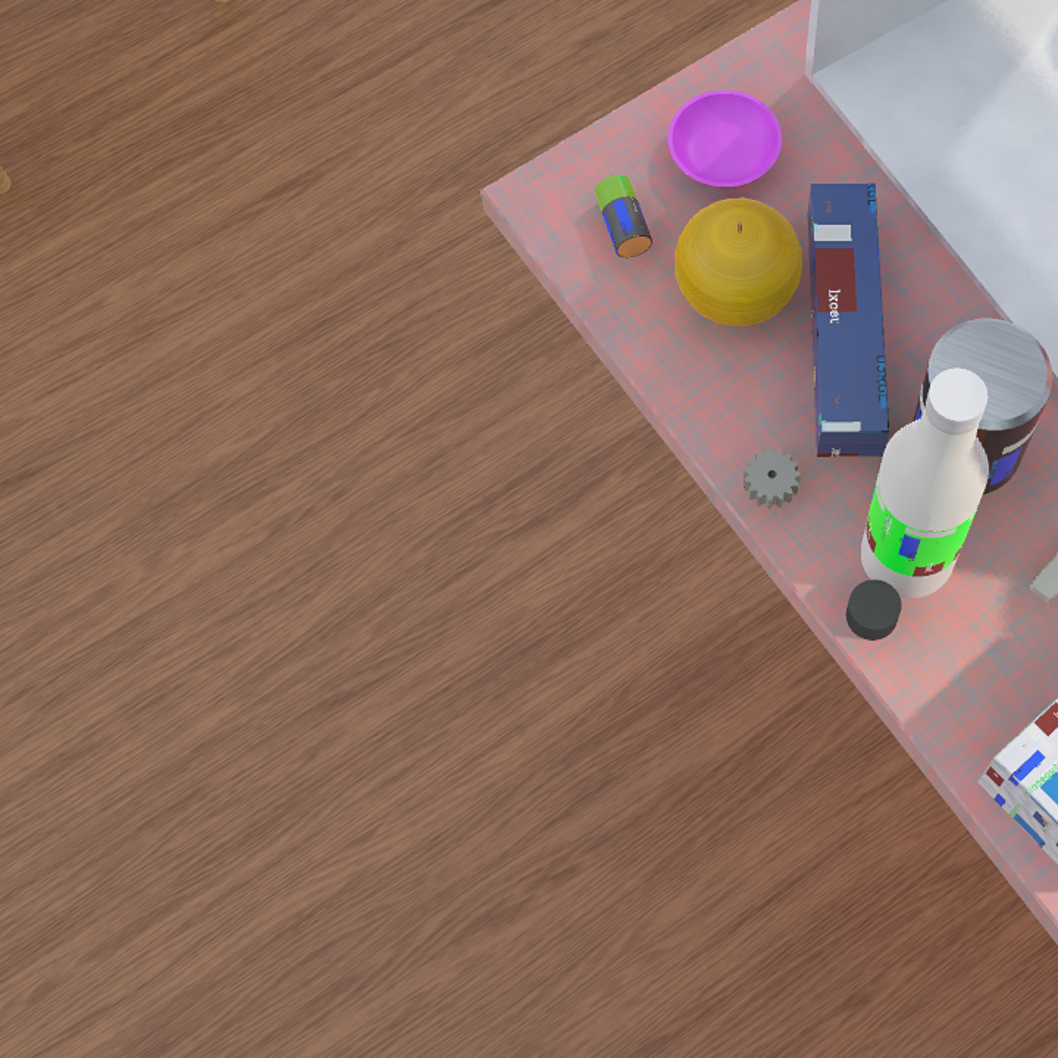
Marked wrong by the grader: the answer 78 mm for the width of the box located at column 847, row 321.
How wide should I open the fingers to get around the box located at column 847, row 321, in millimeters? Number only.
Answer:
46
